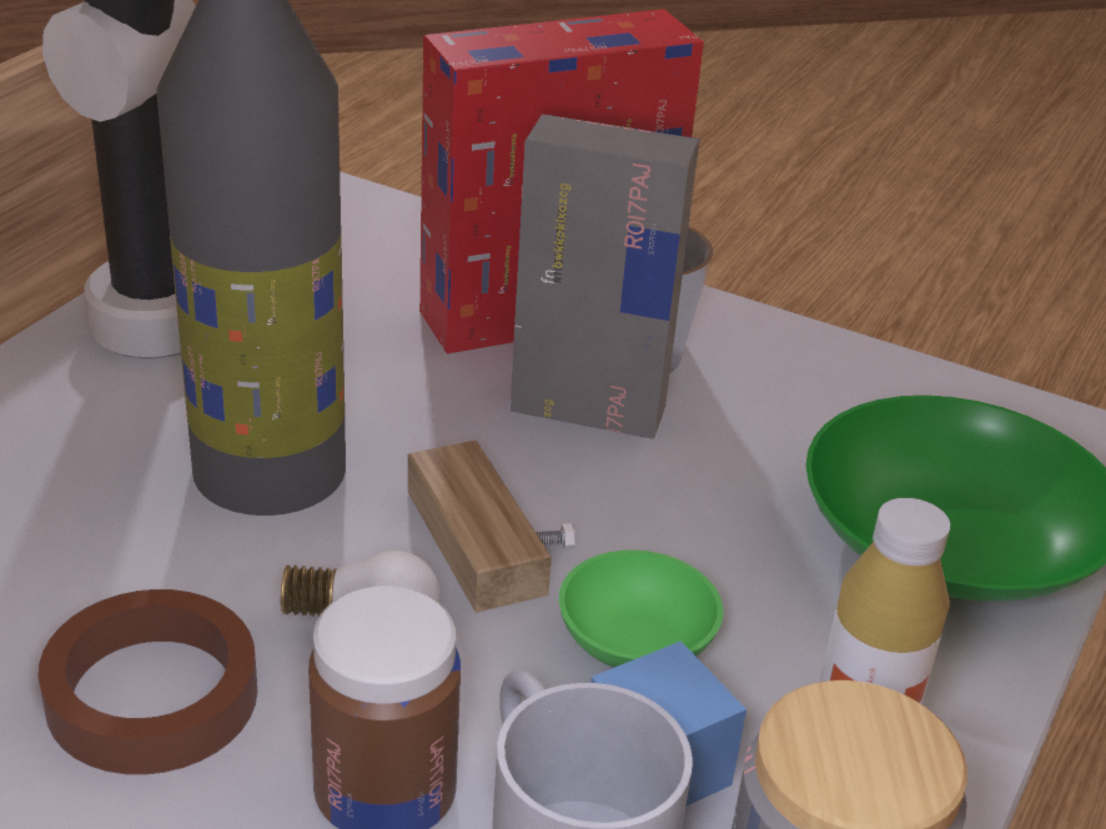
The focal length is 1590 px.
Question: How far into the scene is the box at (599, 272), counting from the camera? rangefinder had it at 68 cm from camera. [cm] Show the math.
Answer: Distance from the camera ≈ 68.0 cm (as stated)
So the depth is 68.0 cm.
